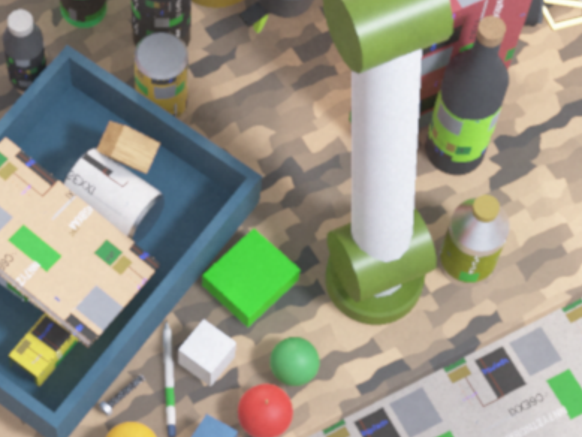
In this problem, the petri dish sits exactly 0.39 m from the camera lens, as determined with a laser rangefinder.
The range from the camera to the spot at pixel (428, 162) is 2.4 m.
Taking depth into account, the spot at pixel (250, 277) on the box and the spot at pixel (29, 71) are 0.39 m apart.
